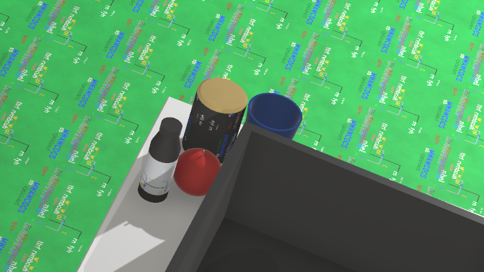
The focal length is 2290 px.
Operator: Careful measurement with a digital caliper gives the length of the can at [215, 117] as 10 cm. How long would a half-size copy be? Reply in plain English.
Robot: That comes to 5 cm.
